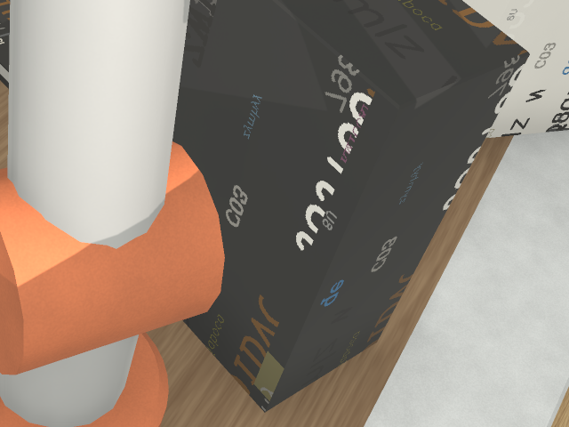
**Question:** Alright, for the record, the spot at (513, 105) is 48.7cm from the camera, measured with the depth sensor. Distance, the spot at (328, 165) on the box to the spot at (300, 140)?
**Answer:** 1.1cm

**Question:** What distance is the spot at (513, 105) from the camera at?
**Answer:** Using the given value, 48.7cm.

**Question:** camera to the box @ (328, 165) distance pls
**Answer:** That's 28.6cm.

